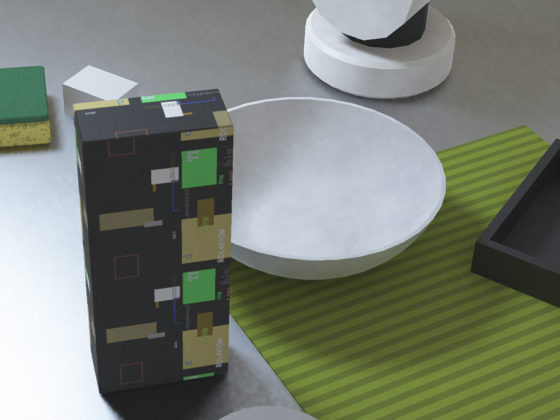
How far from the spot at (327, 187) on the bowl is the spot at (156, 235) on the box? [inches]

9.8 in

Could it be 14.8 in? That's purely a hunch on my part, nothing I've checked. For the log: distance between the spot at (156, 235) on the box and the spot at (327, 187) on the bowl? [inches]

9.8 in

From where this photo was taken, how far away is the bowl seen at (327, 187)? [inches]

35.5 in

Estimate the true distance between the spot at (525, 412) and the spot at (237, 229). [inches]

9.4 in

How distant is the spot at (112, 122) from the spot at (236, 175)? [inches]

10 in

